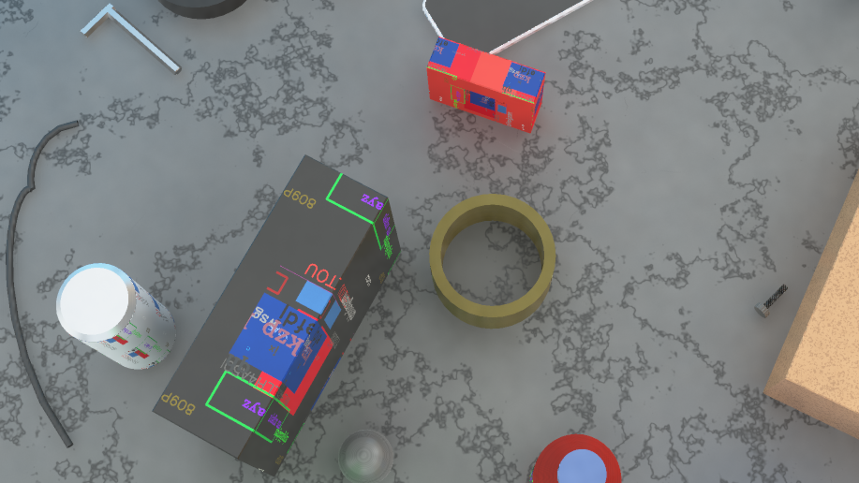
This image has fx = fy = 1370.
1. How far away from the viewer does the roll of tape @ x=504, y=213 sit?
around 1.038 metres
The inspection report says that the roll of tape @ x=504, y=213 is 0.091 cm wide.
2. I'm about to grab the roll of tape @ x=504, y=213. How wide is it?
Roughly 0.091 metres. The 0.091 cm figure must have the wrong number or unit.
